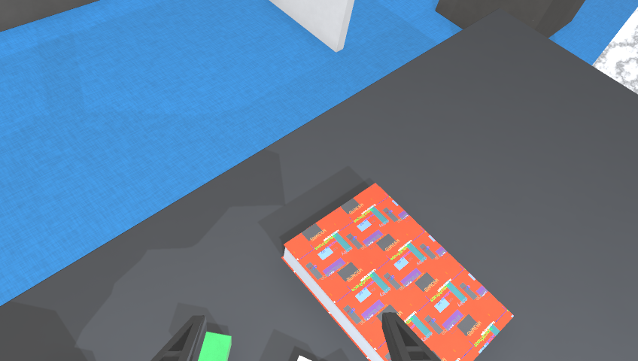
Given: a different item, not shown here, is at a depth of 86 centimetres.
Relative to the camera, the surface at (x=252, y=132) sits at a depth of 162.2 centimetres.
